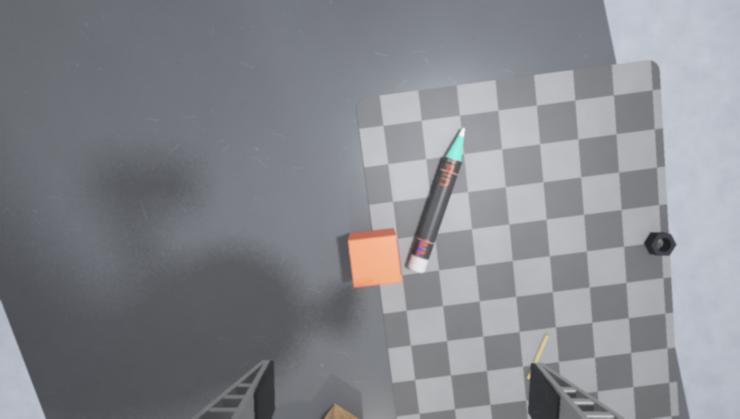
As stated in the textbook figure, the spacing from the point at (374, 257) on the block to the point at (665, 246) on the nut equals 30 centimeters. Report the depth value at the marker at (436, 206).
That's 39.7 centimeters.
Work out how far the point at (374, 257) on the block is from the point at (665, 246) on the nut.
It comes to 30 centimeters.
